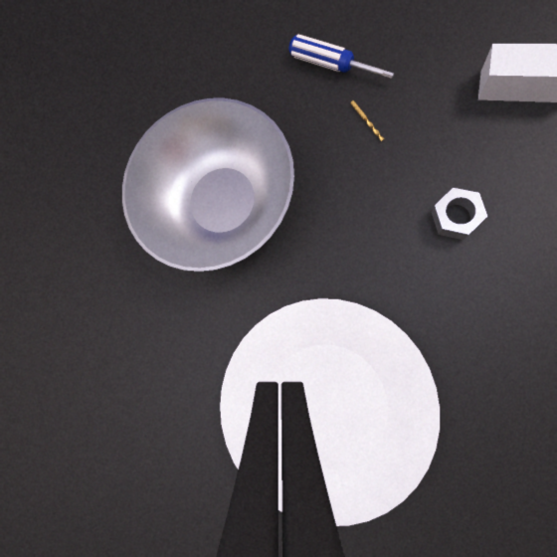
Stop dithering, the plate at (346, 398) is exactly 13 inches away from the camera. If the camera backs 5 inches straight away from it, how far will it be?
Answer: 18 inches
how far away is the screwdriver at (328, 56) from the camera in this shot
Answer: 14.5 inches
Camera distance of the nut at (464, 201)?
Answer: 13 inches
